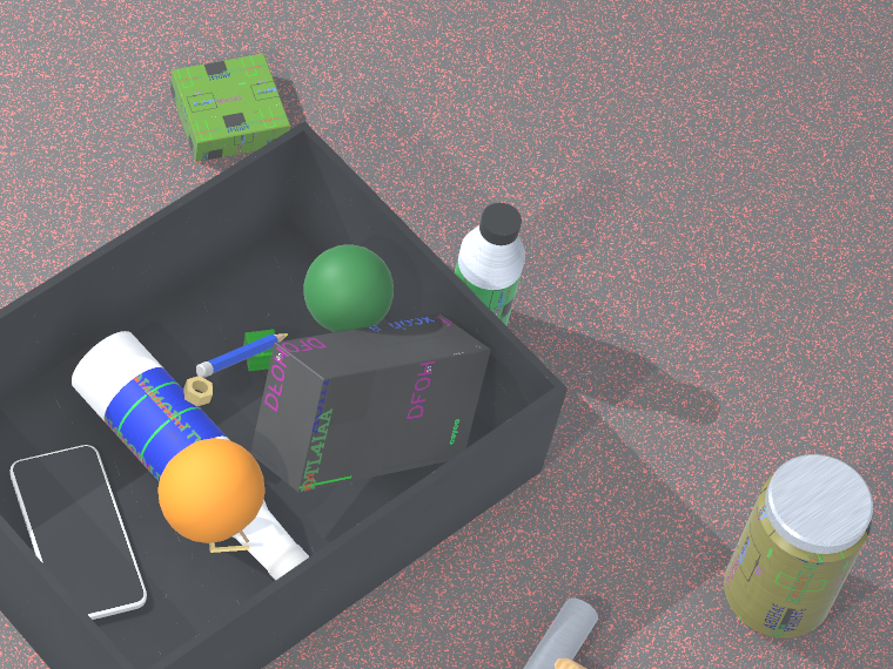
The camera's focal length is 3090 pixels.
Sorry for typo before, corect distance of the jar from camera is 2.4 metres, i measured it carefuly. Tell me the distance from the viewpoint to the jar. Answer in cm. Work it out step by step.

Distance = 240.0 cm (as stated)
So the depth is 240.0 cm.
